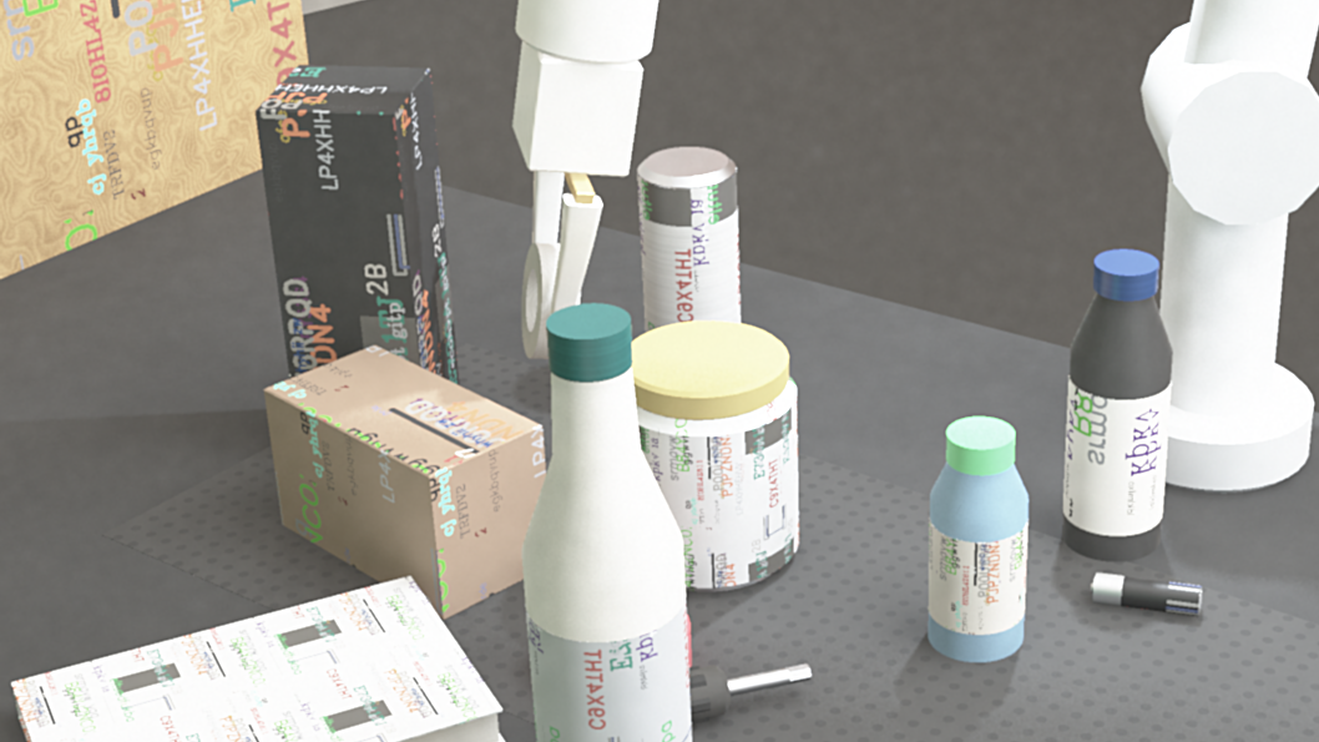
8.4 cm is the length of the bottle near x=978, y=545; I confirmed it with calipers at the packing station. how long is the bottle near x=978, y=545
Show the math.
Actual span ≈ 8.4 cm (from the question)
So the length is 8.4 cm.
